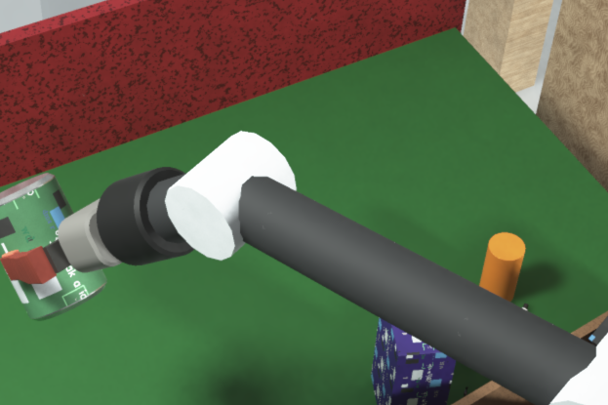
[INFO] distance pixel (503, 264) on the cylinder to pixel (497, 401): 201 mm
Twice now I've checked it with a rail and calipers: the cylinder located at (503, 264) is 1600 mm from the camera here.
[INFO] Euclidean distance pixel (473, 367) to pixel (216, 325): 746 mm
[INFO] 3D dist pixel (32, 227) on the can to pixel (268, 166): 263 mm
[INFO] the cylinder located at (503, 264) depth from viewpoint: 1600 mm
